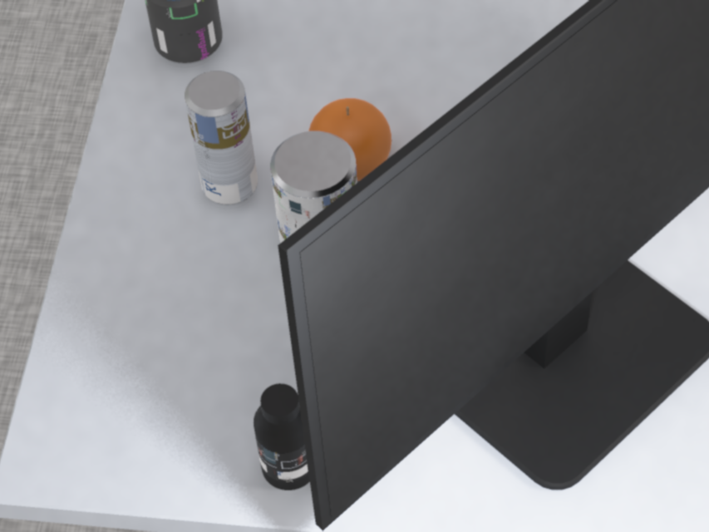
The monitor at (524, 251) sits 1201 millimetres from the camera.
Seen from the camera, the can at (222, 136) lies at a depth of 1457 millimetres.
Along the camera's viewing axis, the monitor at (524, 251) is 1201 millimetres out.
